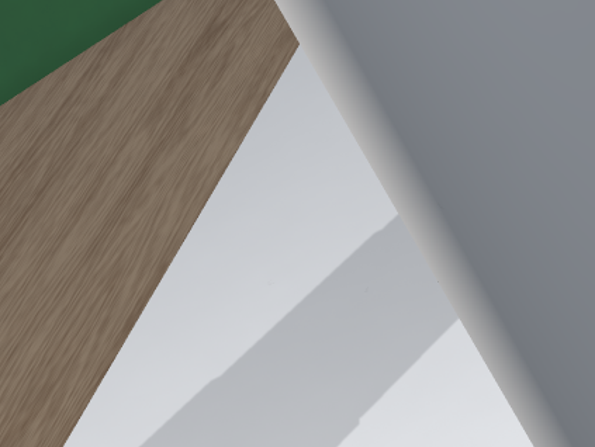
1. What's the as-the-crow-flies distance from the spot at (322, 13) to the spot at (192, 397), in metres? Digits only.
0.72
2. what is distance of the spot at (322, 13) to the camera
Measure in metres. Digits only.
0.2
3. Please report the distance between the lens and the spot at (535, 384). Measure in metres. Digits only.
0.241
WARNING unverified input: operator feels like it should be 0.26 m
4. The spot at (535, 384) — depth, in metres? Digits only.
0.241
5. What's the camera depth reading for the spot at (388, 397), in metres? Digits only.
0.86
